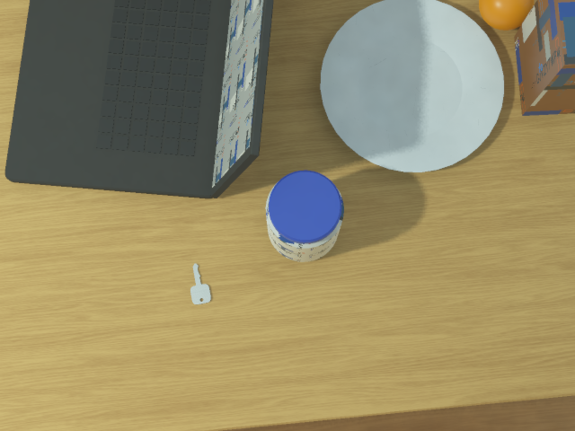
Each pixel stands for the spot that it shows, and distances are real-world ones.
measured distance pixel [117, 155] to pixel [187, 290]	17.2 cm
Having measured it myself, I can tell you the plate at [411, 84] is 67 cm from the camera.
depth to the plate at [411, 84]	67 cm
